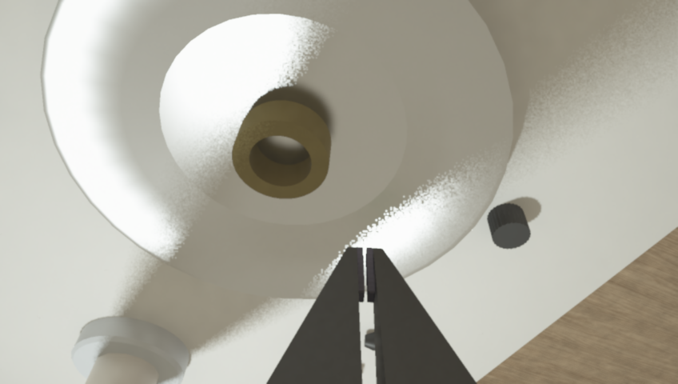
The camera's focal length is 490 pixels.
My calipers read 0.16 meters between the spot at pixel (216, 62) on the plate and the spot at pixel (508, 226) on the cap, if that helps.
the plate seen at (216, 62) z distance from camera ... 0.209 meters.
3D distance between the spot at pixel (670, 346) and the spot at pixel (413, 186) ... 1.824 meters.
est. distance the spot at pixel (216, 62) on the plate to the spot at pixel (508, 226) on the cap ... 0.16 meters.
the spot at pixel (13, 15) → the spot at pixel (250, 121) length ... 0.106 meters.
